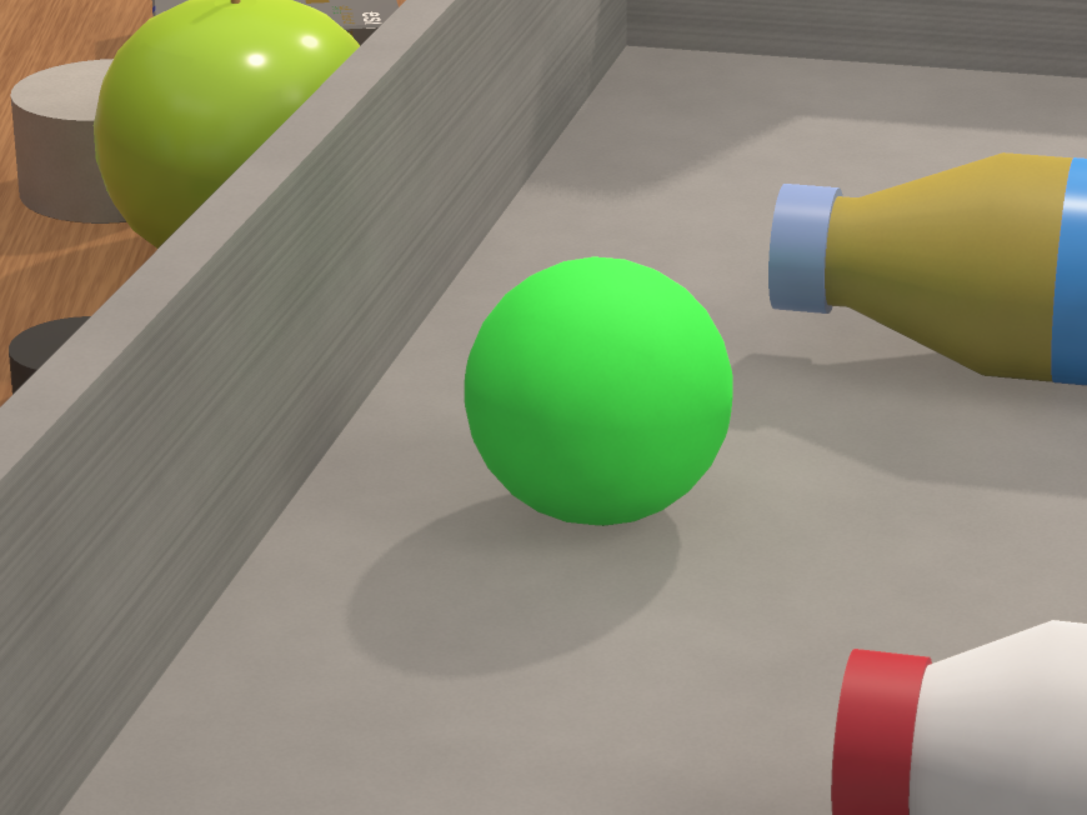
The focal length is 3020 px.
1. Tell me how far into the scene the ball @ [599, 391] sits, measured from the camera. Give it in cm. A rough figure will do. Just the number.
61
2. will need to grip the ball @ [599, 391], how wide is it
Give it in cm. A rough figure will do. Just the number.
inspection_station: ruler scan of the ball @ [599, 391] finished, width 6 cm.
6
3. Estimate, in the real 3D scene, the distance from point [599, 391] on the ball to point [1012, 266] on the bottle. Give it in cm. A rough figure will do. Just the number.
13
